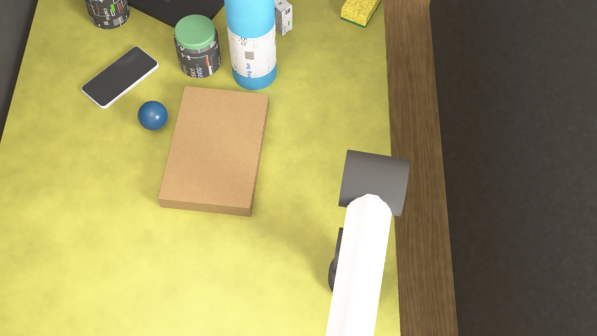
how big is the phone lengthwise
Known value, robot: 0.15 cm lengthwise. About 0.15 meters, going by the photo. Is 0.15 cm a typo?
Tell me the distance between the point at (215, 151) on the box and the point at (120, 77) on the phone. Around 0.28 meters
